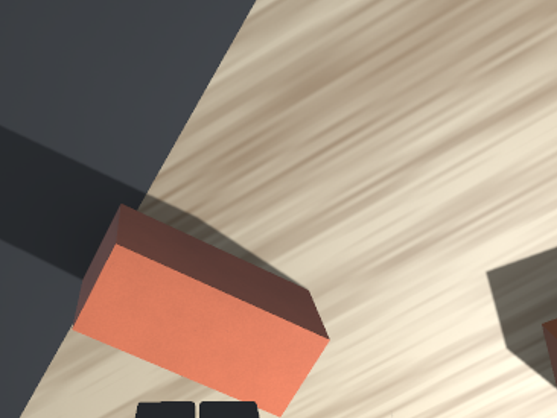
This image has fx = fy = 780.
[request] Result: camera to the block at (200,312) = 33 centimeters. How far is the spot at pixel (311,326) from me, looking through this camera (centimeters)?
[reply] 35
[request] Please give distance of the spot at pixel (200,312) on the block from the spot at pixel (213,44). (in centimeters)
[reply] 12
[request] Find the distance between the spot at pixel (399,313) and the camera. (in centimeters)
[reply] 40
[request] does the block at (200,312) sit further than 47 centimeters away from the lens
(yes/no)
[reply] no
